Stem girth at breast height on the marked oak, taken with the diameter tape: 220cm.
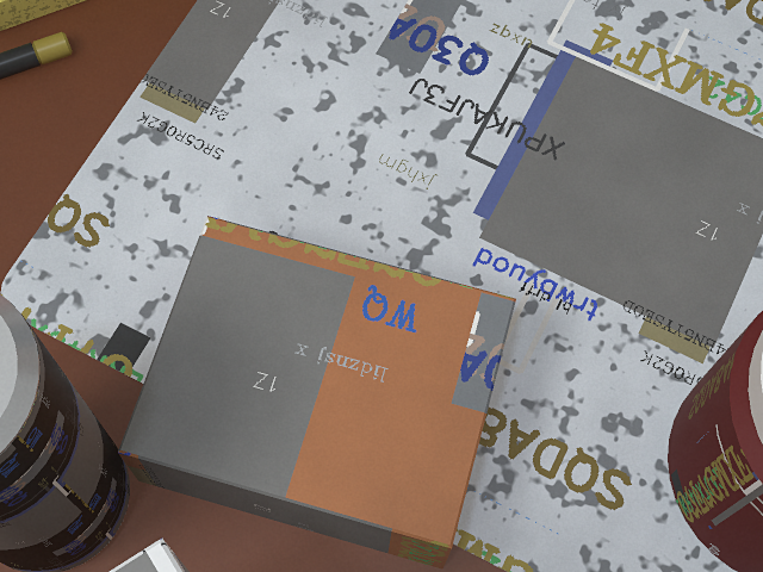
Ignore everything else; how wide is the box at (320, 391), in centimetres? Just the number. 10.7
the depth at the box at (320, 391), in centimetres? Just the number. 37.7
